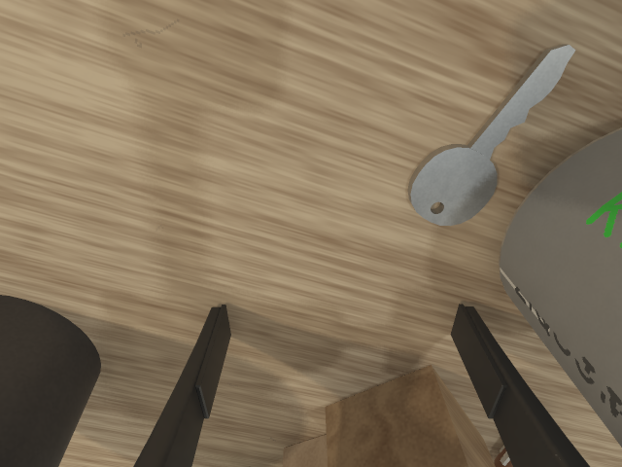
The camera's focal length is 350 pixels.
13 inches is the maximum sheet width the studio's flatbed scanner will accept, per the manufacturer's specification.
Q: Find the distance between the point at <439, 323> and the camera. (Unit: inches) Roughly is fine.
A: Depth: 5 inches.
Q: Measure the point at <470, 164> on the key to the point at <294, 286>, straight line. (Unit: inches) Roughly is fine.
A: That's roughly 3 inches.
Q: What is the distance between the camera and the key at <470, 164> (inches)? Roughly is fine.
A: Depth: 4 inches.
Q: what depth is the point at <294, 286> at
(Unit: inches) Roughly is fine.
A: It's about 5 inches away.
